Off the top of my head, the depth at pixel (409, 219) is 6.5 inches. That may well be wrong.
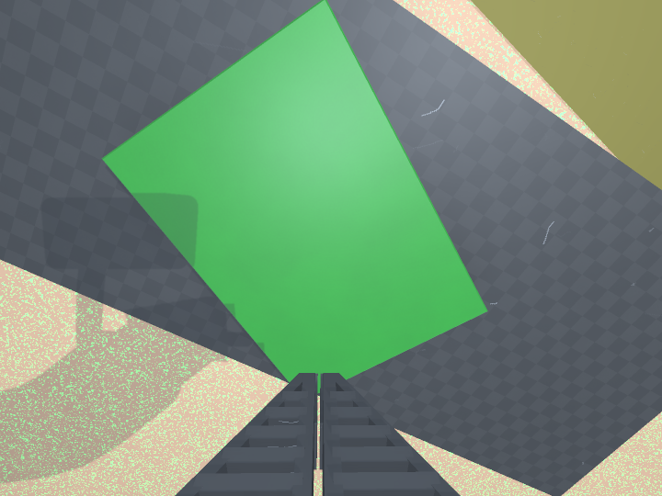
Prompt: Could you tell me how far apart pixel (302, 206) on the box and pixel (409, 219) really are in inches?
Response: 2.4 inches

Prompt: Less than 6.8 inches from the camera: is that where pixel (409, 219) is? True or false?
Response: False

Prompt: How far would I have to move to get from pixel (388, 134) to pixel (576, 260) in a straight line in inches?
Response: 6.5 inches

